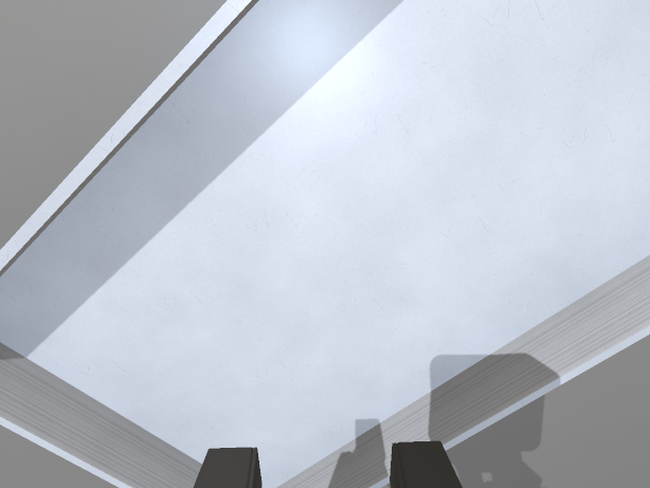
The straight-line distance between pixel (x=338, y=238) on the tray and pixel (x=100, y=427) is 13.8 cm.
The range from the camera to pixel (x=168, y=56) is 14.7 cm.
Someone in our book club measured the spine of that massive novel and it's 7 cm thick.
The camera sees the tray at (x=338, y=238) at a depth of 17.8 cm.
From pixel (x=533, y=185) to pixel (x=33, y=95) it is 17.6 cm.
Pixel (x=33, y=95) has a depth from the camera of 15.1 cm.
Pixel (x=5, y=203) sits 16.8 cm from the camera.
